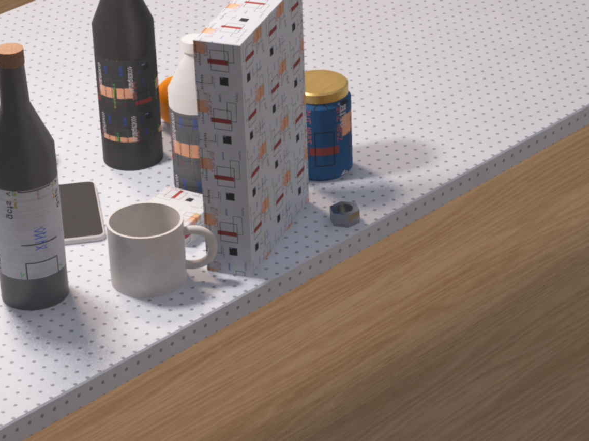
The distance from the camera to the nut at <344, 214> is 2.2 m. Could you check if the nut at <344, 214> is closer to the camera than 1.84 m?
No
